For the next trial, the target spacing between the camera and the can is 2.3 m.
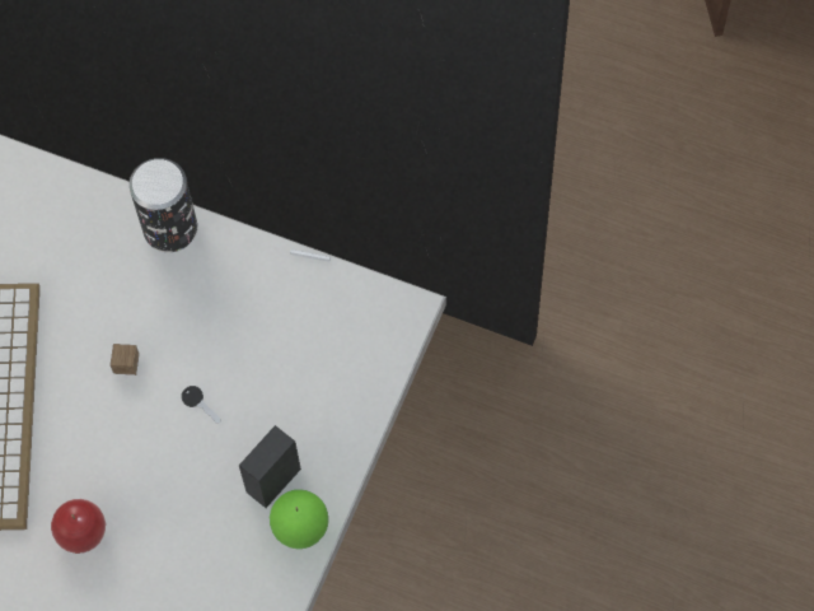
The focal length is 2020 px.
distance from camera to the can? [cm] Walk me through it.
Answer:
Real size ≈ 6.3 cm
Endpoints: (138, 213), (190, 197)
Apparent size = √((190 - 138)² + (213 - 197)²) = 54 px
Depth = focal length × real size / apparent size = 2020 × 6.3 / 54 = 235.7 cm
